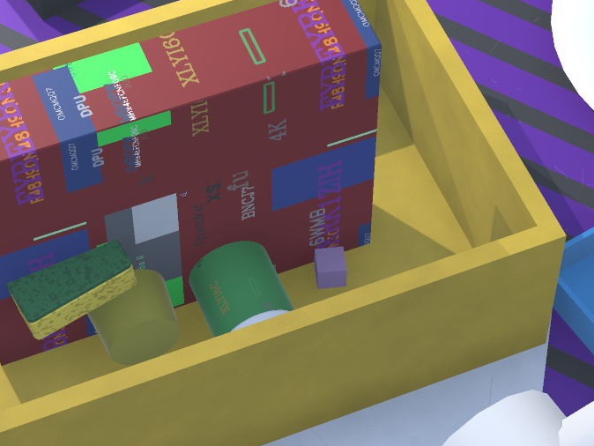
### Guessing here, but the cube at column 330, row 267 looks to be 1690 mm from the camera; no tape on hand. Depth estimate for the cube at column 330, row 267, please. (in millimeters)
1313

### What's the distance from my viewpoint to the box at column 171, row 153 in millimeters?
1185

